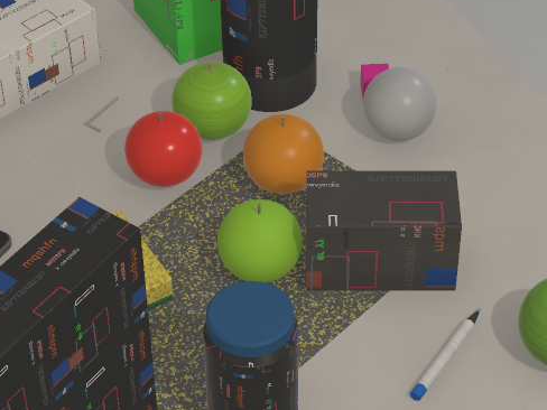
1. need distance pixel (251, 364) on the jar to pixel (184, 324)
17.4 cm
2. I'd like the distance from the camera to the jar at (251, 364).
118.2 cm
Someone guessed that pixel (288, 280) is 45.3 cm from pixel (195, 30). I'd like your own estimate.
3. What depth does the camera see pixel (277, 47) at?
147.9 cm
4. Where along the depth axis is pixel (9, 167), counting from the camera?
148.2 cm
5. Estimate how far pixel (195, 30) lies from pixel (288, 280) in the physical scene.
30.6 cm
